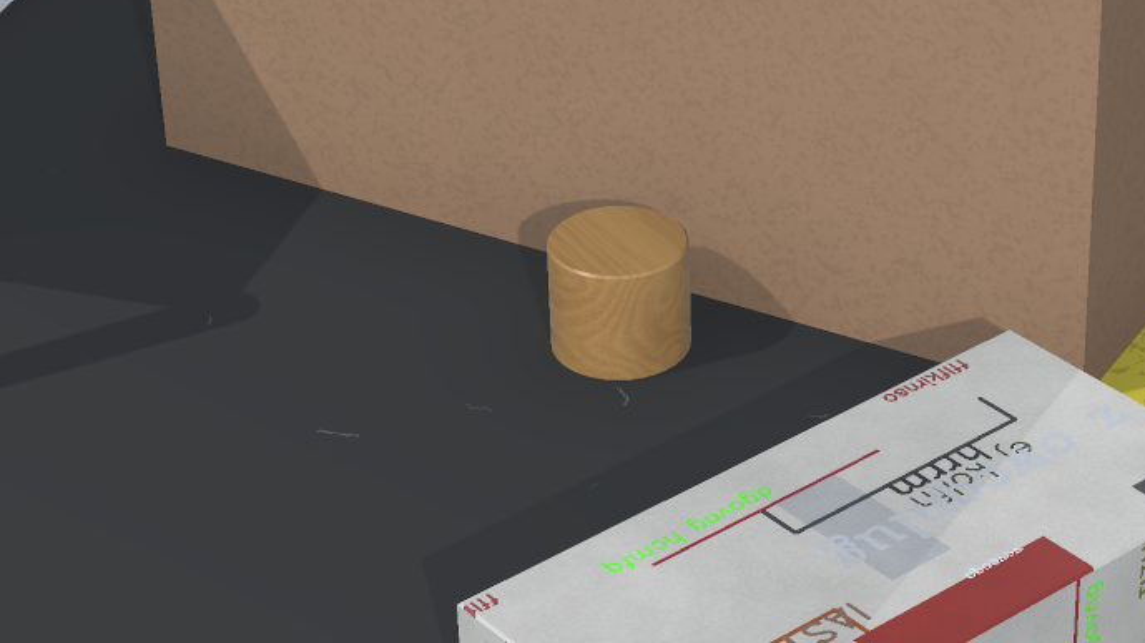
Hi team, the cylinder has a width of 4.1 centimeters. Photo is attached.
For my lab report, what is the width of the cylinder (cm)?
4.1 centimeters

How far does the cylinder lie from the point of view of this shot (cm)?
98.1 centimeters

